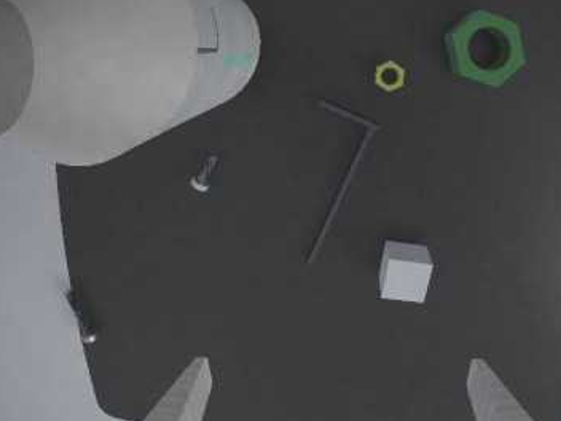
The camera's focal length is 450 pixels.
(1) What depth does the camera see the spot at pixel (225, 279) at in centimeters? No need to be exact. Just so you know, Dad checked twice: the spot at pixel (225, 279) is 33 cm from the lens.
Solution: 33
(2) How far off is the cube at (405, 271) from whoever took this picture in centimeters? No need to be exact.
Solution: 28
